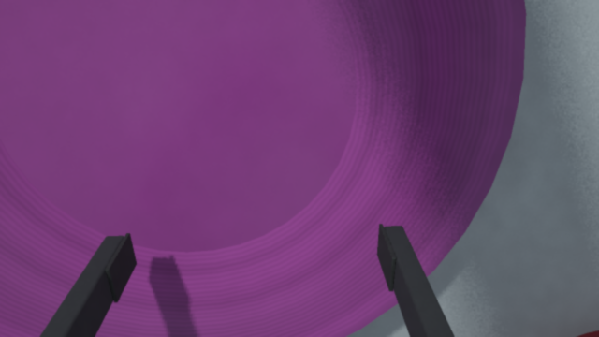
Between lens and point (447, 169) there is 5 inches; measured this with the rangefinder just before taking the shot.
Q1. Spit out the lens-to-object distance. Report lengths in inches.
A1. 5 inches

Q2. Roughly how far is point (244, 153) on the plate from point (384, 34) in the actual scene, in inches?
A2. approximately 2 inches

